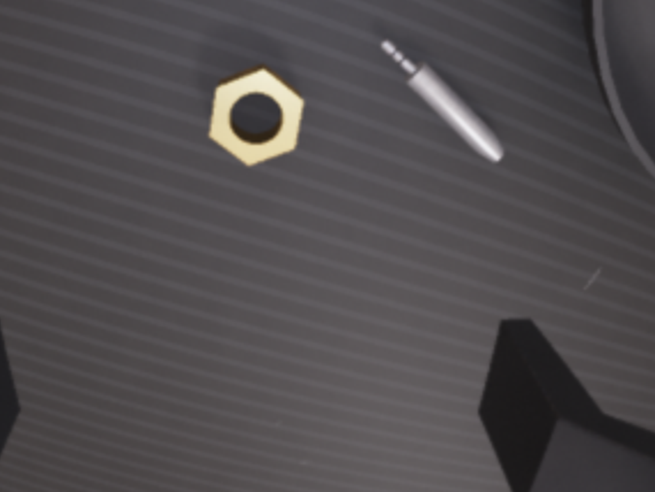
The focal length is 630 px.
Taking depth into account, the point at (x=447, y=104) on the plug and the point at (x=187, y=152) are 9 cm apart.
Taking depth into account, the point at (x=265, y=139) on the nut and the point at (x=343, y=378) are 10 cm apart.
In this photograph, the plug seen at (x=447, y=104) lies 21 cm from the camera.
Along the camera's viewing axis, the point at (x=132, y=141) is 21 cm out.
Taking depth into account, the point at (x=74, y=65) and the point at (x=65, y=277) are 8 cm apart.
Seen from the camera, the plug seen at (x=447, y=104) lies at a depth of 21 cm.
